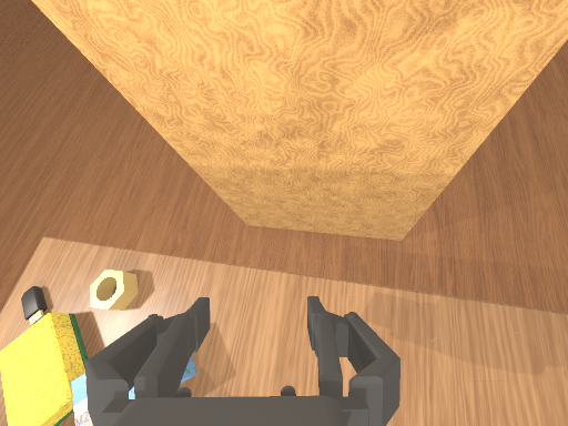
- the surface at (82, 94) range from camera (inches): 67.4
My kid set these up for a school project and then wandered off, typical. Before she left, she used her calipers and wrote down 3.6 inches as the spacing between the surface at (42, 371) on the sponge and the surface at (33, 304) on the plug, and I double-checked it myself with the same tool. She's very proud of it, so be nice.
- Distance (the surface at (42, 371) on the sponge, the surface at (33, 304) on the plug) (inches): 3.6
